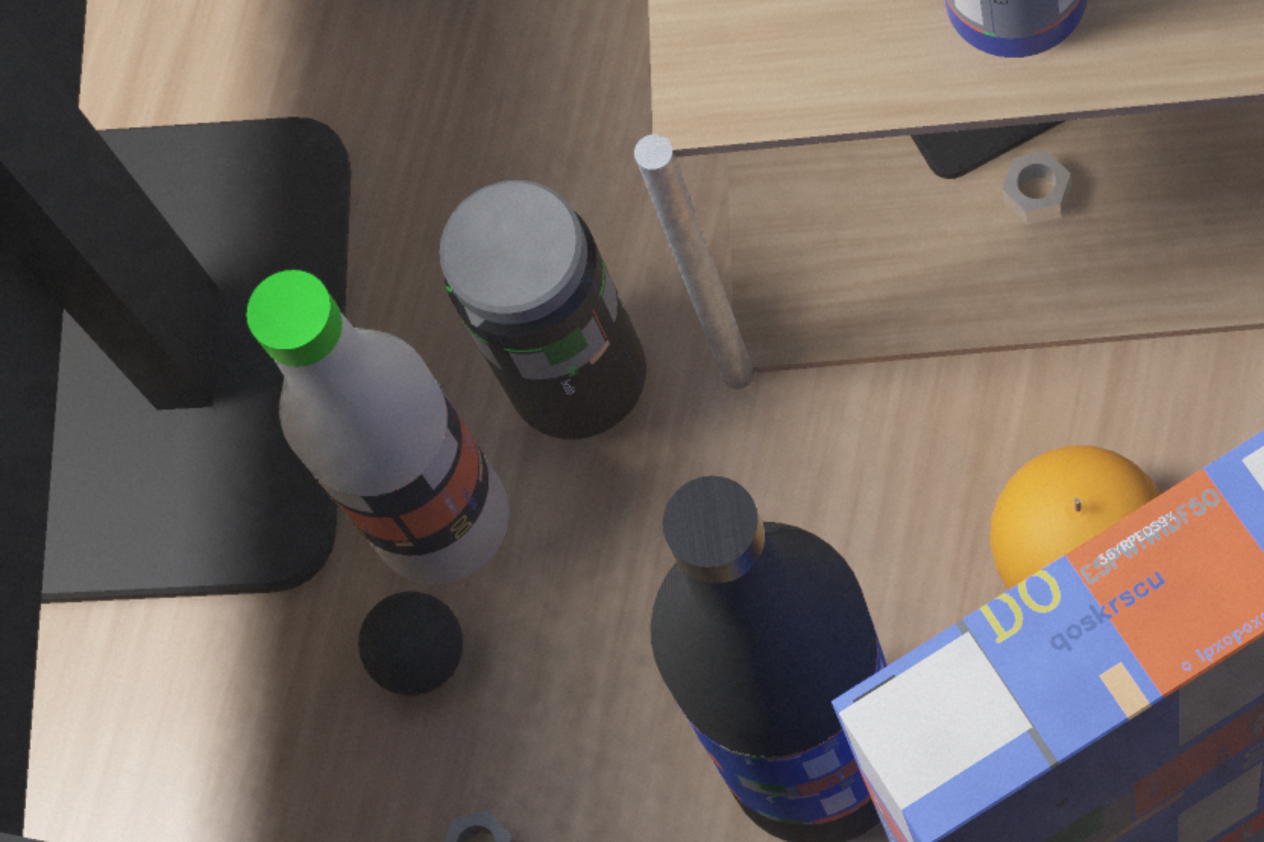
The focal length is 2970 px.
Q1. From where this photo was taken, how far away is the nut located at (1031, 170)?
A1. 49.8 inches

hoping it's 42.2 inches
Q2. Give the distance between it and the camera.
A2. 49.8 inches

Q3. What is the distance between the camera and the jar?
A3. 44.7 inches

